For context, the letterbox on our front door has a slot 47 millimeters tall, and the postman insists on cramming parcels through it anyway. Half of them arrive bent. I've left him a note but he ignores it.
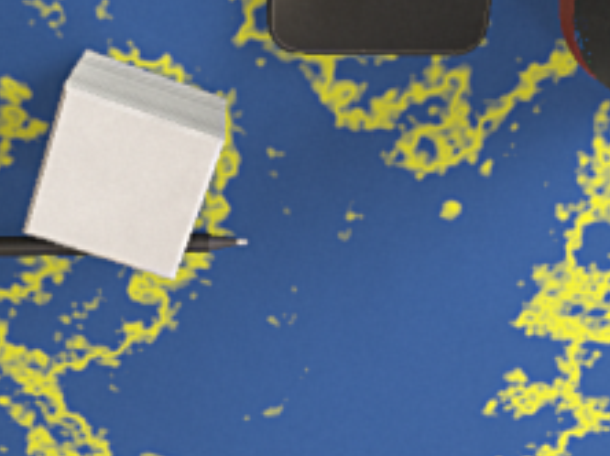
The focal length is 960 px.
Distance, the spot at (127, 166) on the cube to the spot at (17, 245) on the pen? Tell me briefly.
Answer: Straight line: 76 millimeters.
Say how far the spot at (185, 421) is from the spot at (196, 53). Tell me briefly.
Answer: Estimated: 146 millimeters.
